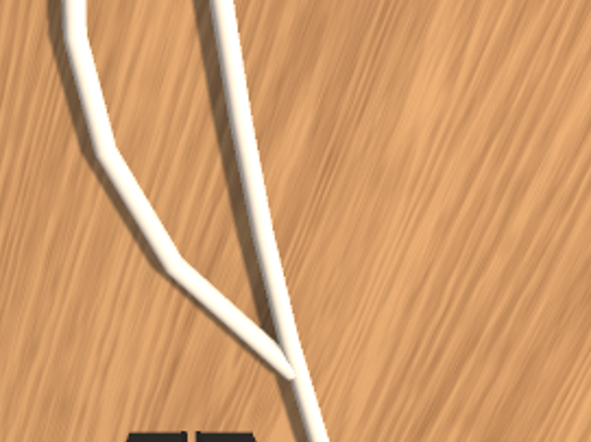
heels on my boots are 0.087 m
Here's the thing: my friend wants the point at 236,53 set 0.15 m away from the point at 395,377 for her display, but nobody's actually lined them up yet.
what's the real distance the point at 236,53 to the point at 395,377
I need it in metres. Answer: 0.076 m
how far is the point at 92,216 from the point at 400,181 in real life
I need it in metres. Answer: 0.058 m
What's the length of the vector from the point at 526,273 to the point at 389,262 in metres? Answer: 0.027 m
